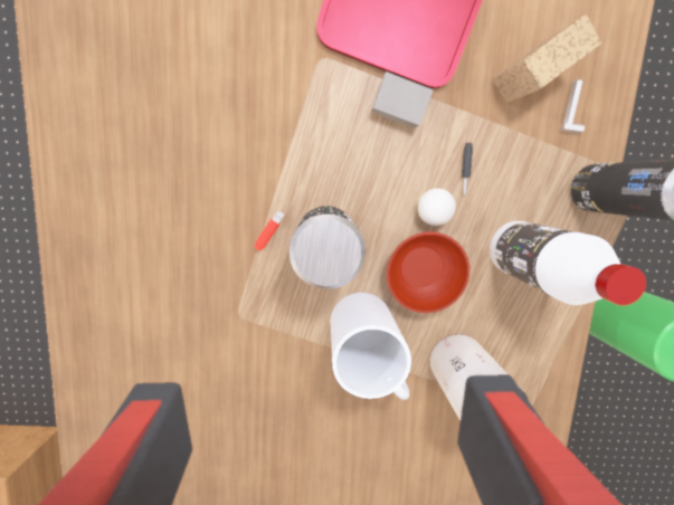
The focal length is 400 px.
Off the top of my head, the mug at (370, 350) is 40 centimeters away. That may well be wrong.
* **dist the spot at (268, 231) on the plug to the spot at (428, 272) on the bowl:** 19.1 centimeters
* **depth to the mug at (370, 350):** 48 centimeters
